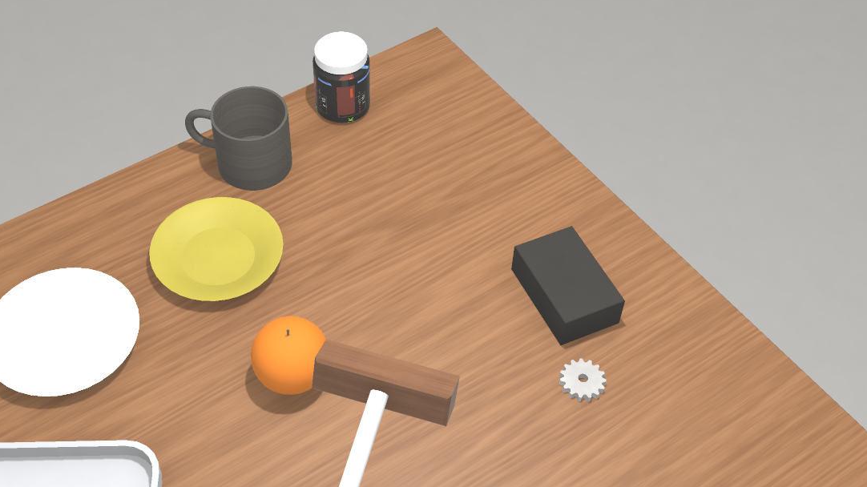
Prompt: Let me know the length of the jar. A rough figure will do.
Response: About 0.11 meters

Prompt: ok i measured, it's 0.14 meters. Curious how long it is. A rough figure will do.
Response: 0.14 meters

